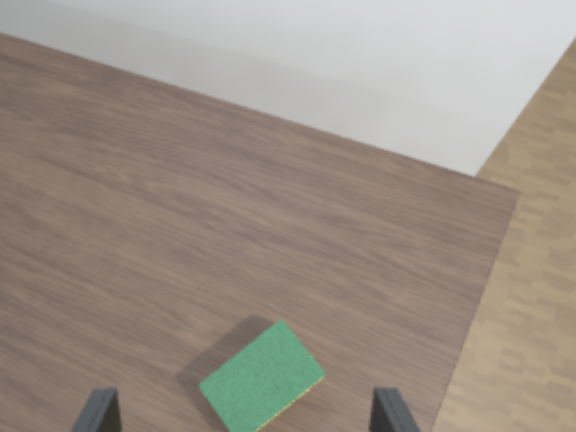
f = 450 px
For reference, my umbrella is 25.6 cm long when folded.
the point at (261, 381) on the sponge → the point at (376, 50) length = 55 cm
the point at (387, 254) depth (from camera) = 45.3 cm
